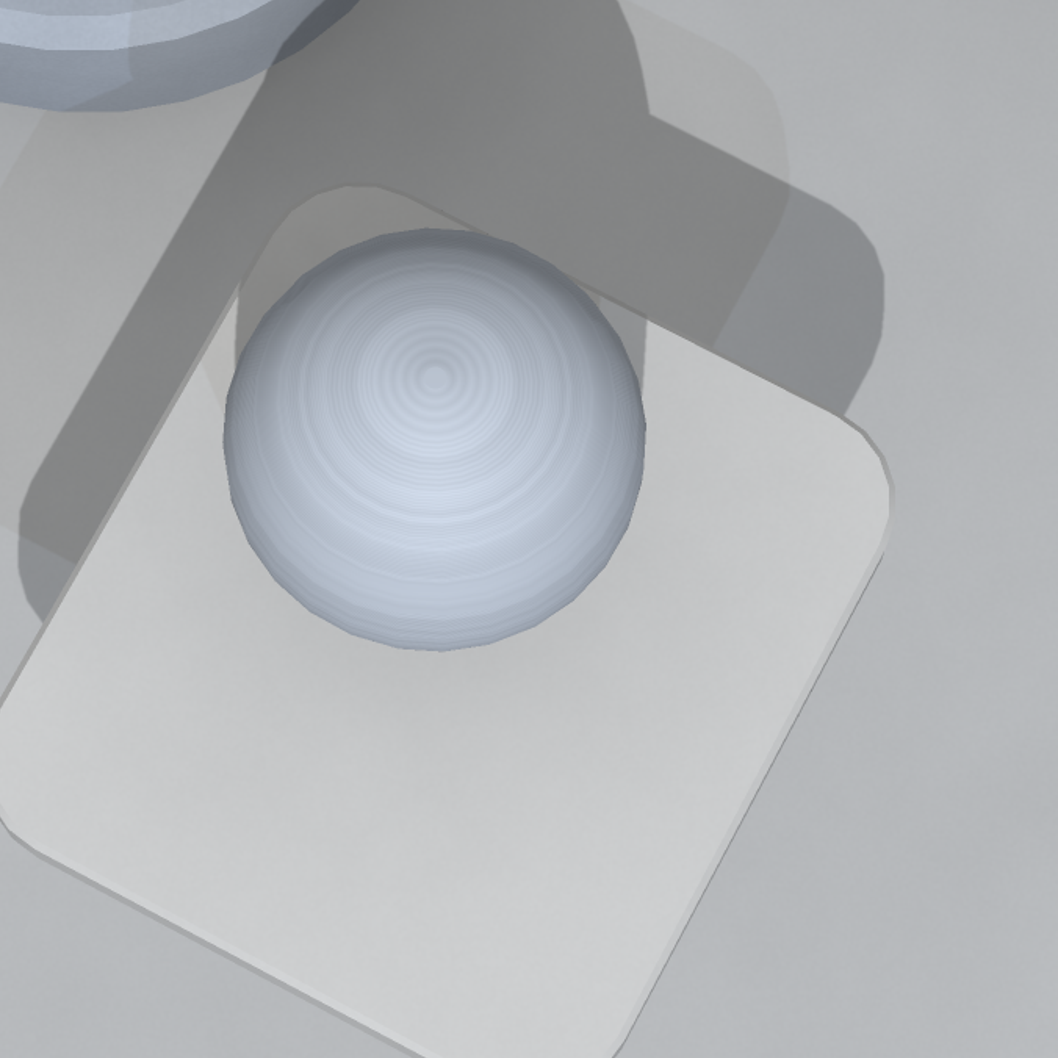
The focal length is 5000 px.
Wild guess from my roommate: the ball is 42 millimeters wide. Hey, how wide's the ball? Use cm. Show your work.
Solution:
Depth ≈ 65.9 cm
Endpoints: (228, 471), (642, 407)
Apparent span = √((642 − 228)² + (471 − 407)²) = 419 px
True span = depth × apparent span / focal length = 65.9 × 419 / 5000 = 5.5 cm
